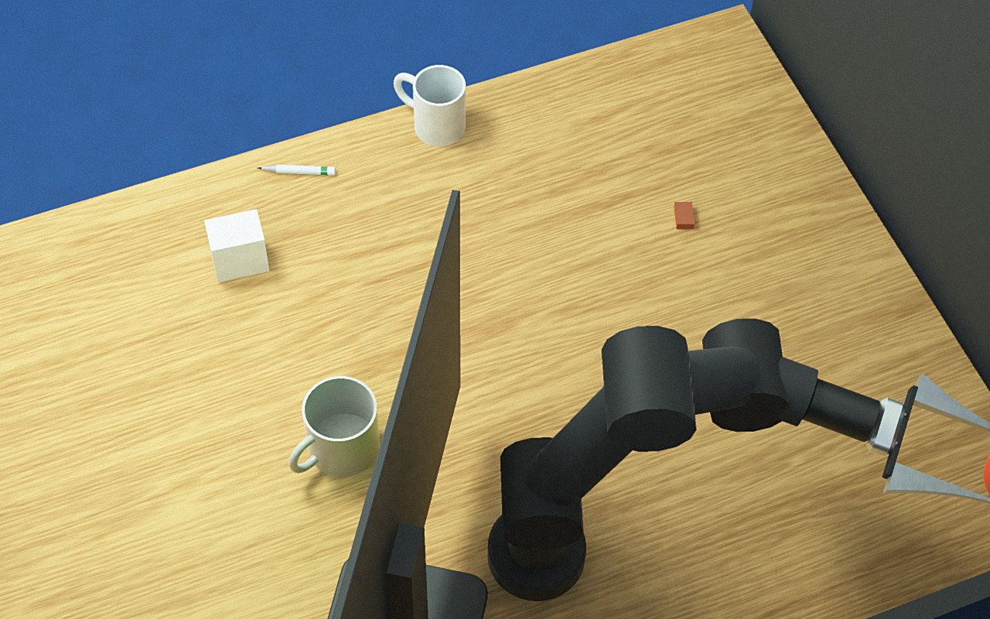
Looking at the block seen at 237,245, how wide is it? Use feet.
0.2
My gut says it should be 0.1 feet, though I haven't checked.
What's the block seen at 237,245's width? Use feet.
0.2
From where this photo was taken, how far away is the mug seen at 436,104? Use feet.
7.5
